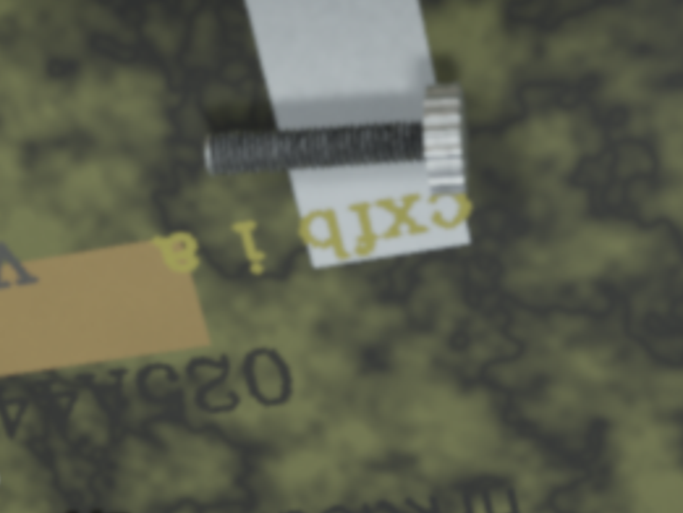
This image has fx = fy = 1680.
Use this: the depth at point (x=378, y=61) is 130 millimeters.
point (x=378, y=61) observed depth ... 130 millimeters.
